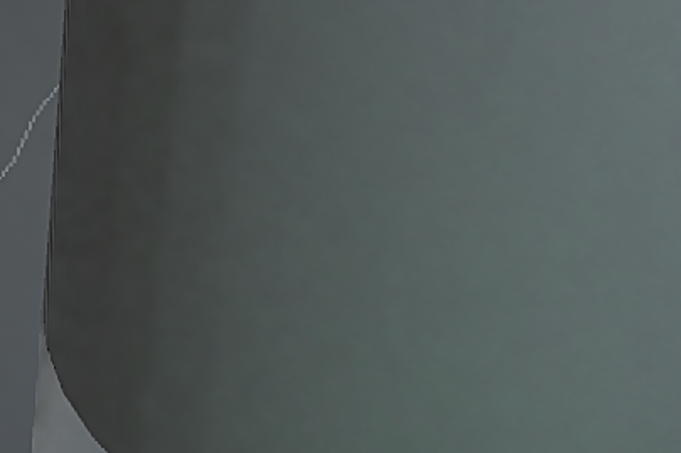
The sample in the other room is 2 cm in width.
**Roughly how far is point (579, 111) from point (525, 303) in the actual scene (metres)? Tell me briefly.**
About 0.02 m apart.

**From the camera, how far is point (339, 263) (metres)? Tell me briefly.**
0.266 m or so.

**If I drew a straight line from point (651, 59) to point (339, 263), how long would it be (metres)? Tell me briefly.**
Looks like 0.034 m.

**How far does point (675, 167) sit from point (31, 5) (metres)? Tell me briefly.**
Straight line: 0.417 m.

